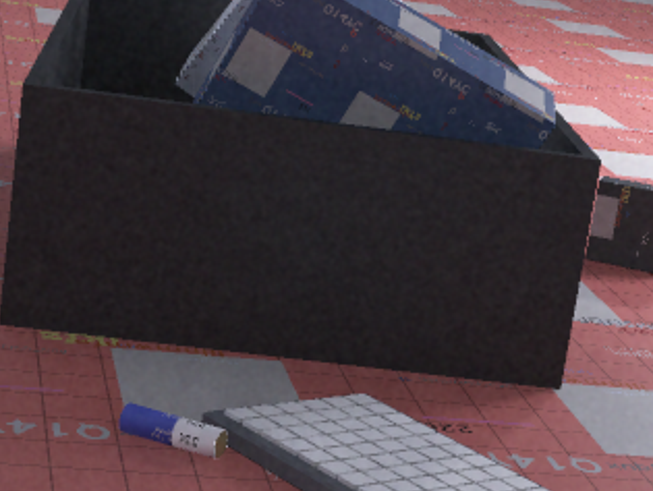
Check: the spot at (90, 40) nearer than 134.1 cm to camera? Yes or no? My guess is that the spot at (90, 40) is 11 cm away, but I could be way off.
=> No.
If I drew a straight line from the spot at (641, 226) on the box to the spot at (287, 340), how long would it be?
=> Around 52.1 cm.
